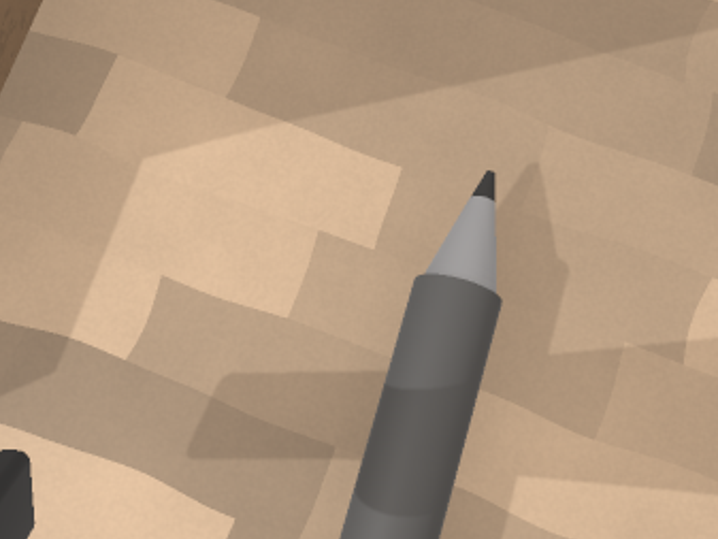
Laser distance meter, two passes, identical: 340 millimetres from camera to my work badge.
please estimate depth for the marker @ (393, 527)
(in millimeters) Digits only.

140

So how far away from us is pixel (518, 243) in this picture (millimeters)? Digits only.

166

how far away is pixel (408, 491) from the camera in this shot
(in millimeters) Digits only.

141

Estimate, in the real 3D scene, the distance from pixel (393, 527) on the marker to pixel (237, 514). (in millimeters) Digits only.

26

